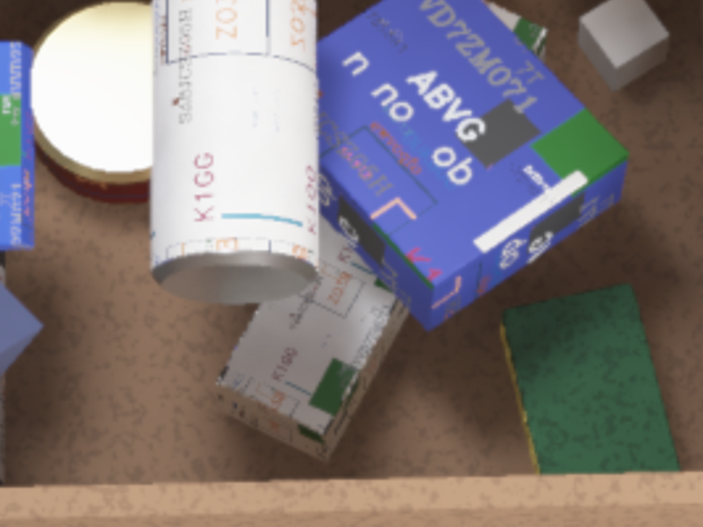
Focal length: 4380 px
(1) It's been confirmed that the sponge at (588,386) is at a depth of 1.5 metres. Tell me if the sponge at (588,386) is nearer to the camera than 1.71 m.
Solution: yes
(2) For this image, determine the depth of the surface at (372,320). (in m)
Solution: 1.5 m
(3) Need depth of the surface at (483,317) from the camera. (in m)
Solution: 1.53 m
